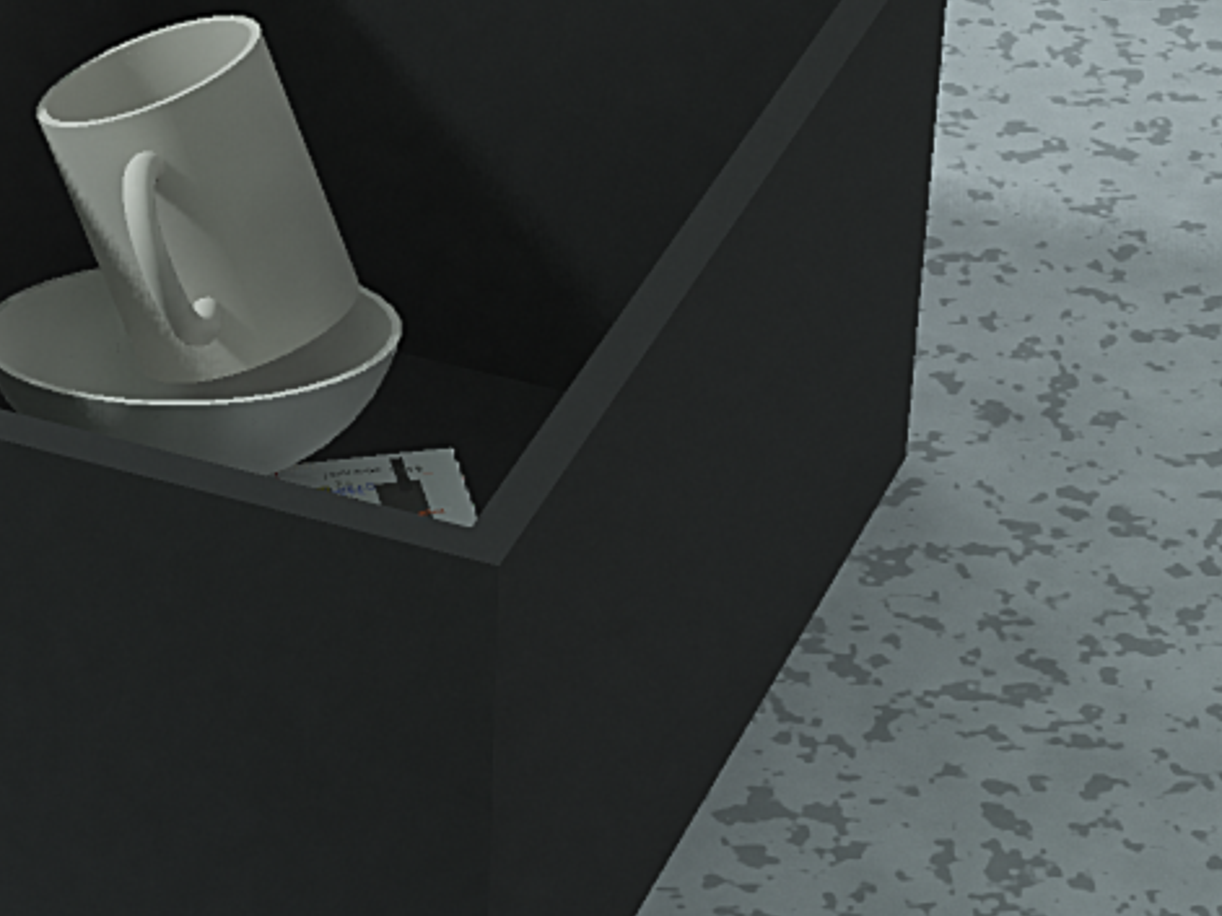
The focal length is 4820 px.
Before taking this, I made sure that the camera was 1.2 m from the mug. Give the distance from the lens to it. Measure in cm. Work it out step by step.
Distance = 120.0 cm, as given
So the depth is 120.0 cm.
